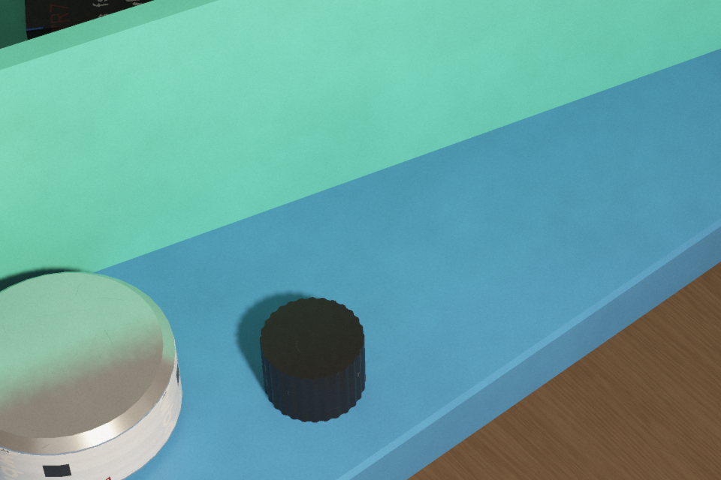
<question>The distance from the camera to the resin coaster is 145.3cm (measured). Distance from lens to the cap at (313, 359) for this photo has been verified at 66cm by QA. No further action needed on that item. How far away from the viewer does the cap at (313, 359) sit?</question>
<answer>66cm</answer>
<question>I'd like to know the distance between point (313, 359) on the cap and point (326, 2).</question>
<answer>Around 13.6cm</answer>
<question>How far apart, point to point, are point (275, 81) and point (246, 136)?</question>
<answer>Around 2.8cm</answer>
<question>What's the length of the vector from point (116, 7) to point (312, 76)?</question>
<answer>Around 14.5cm</answer>
